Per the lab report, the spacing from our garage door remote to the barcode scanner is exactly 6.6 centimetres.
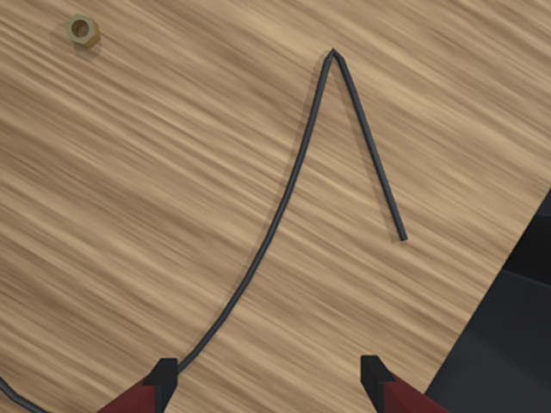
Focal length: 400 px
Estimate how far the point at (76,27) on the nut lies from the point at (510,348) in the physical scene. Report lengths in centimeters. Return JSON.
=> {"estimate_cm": 73}
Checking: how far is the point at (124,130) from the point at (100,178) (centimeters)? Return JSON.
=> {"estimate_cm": 3}
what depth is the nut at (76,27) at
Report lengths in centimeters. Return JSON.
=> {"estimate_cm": 24}
